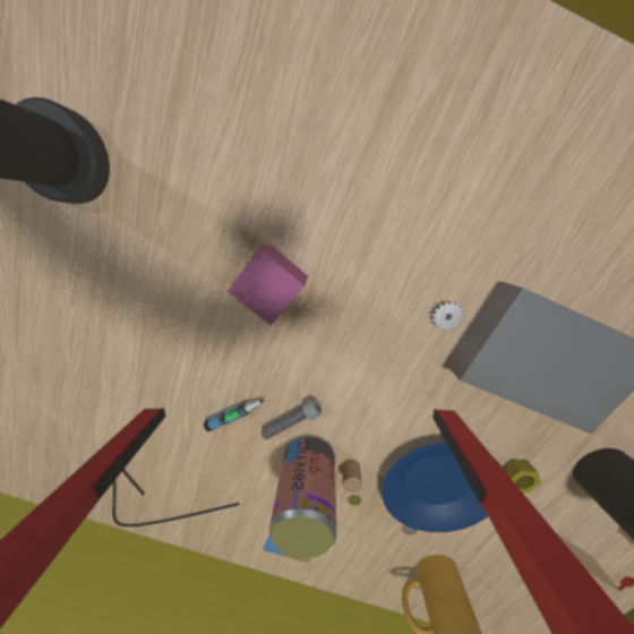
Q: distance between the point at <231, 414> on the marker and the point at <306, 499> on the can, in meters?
Estimated: 0.138 m.
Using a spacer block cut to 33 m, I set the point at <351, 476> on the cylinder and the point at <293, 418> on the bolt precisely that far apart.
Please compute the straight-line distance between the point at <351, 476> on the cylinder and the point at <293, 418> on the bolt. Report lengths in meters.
It looks closer to 0.115 m, so I'd double-check that 33 m.
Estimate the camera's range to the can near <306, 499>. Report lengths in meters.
Around 0.283 m.
